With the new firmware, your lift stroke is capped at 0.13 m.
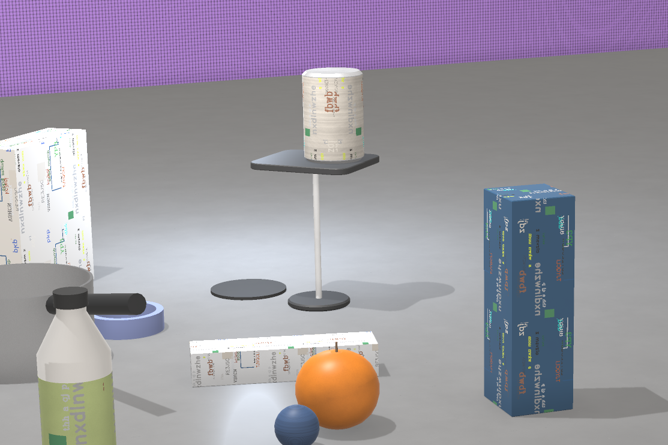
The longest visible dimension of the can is 0.12 m.
